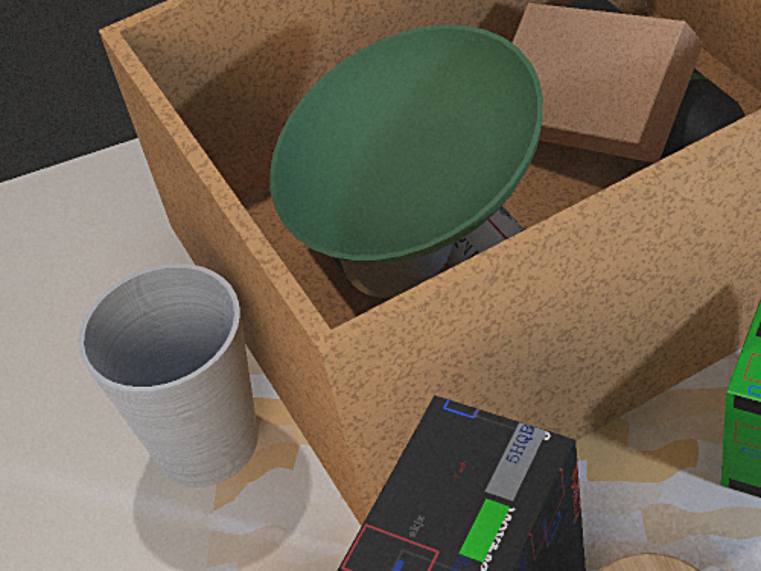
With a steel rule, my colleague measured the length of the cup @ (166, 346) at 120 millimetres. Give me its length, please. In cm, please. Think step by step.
Actual size = 12.0 cm (as stated)
There's nothing to calculate: the length is 12.0 cm.
